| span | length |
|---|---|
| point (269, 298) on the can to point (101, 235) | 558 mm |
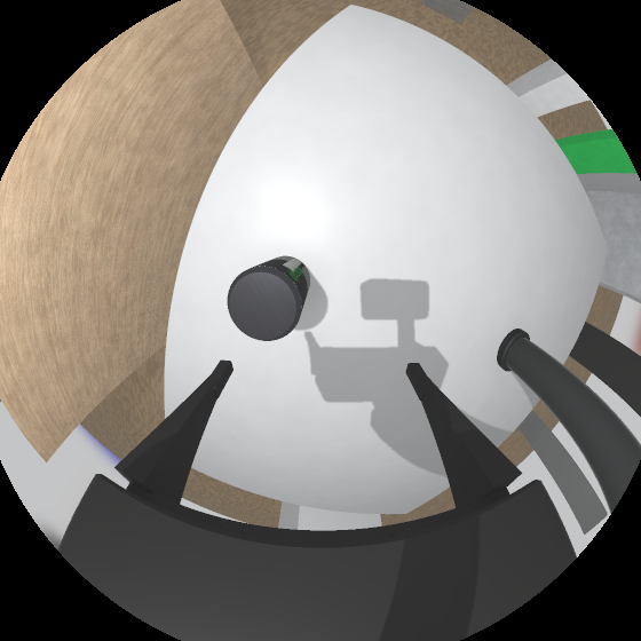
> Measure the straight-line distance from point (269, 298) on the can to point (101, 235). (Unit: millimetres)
558 mm
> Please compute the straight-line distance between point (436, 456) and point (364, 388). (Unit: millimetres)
348 mm
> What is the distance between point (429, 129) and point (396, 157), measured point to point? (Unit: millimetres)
83 mm
